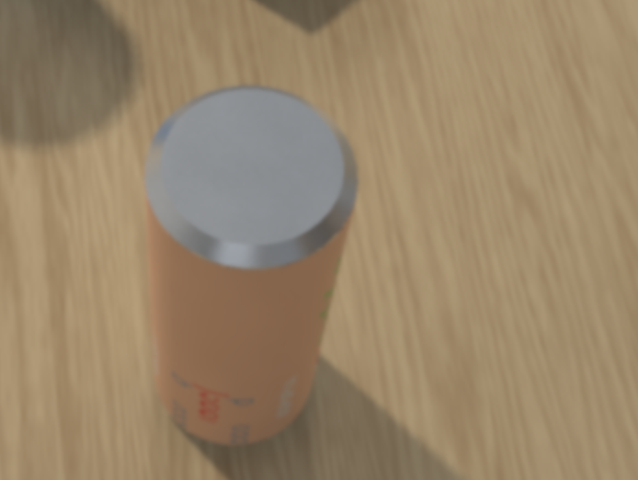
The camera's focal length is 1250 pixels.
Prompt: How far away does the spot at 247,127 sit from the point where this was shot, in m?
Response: 0.311

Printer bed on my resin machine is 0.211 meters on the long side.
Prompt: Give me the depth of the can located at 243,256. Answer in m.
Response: 0.296

